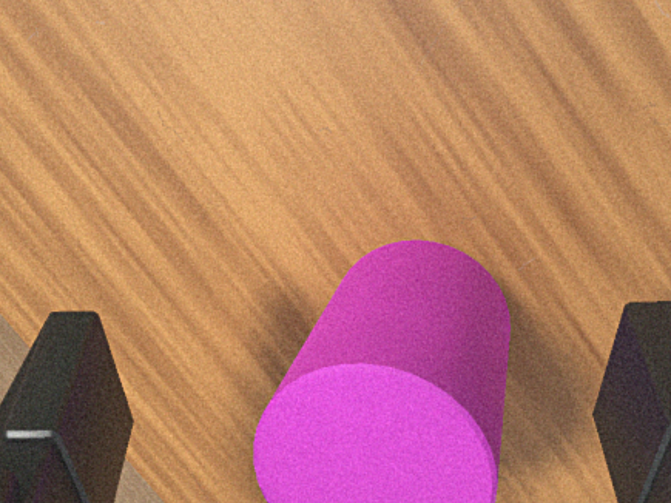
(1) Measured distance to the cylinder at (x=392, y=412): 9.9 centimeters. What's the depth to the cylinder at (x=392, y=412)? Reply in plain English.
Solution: The cylinder at (x=392, y=412) has a depth from the camera of 9.9 centimeters.
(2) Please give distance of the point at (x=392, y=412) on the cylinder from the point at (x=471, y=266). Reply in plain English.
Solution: The straight-line distance between the point at (x=392, y=412) on the cylinder and the point at (x=471, y=266) is 4.3 centimeters.
